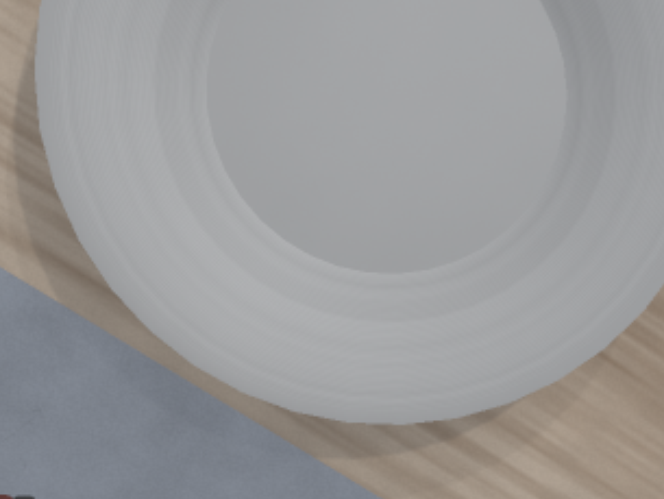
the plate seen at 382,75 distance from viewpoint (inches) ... 8.3
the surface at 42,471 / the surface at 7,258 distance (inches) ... 2.3
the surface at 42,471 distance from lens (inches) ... 10.2
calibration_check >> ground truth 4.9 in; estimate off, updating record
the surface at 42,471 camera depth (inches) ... 4.9
